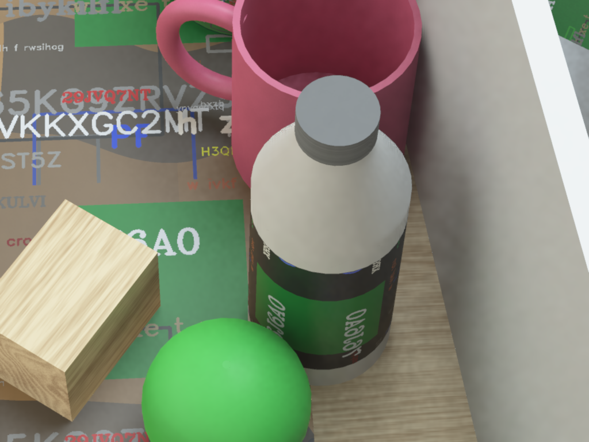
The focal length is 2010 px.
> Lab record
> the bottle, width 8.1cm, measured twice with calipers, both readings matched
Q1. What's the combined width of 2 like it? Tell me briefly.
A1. It works out to 16.2cm.

